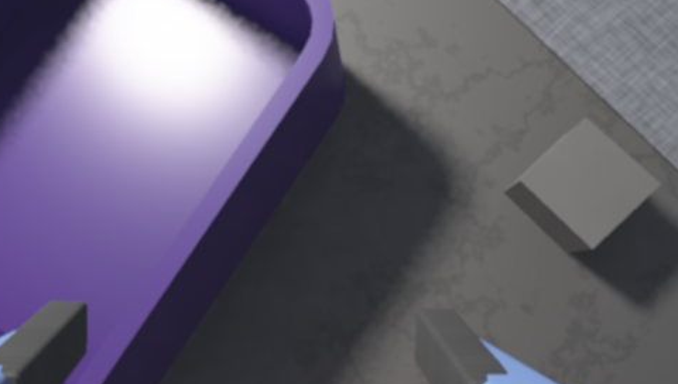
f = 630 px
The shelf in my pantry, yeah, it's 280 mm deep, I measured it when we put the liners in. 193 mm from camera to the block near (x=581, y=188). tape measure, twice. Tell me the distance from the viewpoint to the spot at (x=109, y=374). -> 161 mm
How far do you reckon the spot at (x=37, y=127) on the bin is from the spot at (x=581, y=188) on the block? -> 192 mm
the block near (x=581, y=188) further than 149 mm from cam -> yes
